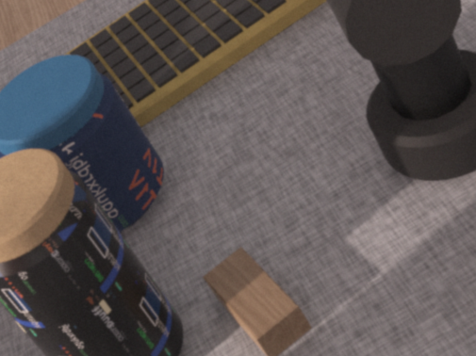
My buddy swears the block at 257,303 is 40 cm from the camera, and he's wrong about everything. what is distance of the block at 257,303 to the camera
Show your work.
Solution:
Physical span: about 2.8 cm
Edges: (236, 320), (277, 285)
Apparent span = sqrt((277 - 236)^2 + (320 - 285)^2) = 54 px
Focal length: about 1070 px
Distance = focal length * physical span / apparent span = 1070 * 2.8 / 54 = 55.5 cm
